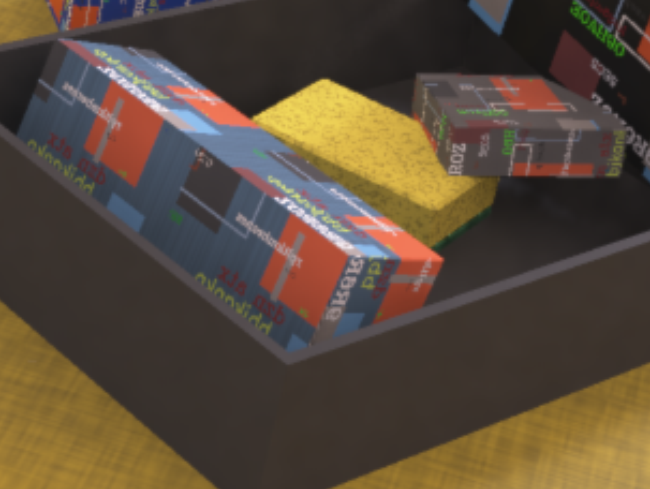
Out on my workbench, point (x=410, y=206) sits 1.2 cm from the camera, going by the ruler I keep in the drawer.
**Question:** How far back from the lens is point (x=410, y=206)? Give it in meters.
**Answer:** I think there's been a mix-up: it looks like 1.168 metres, not 1.2 cm.

